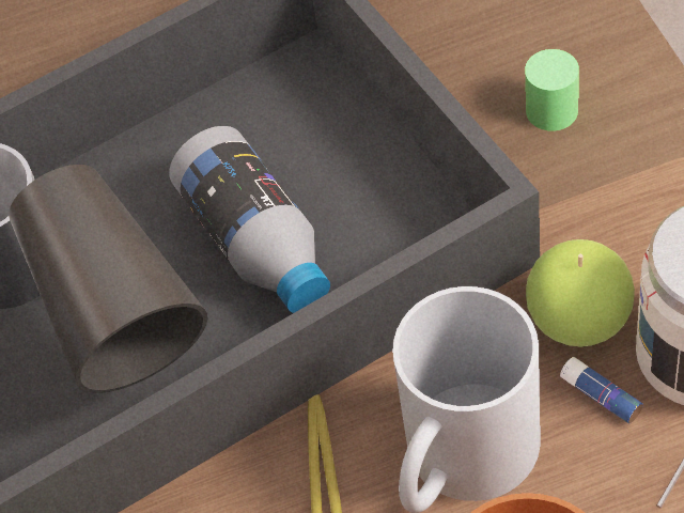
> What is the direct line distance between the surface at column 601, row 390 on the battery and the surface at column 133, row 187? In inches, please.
13.4 inches.
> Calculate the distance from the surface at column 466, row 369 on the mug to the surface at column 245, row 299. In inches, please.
6.1 inches.
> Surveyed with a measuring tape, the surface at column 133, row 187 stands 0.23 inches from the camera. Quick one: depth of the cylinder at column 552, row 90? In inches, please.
42.6 inches.
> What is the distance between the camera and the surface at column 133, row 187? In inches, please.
I think there's been a mix-up: it looks like 44.2 inches, not 0.23 inches.
